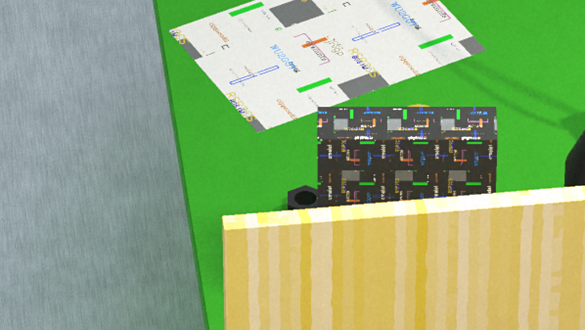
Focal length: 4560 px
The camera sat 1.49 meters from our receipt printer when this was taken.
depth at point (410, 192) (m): 4.67
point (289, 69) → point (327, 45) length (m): 0.06
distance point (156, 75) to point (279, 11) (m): 0.95
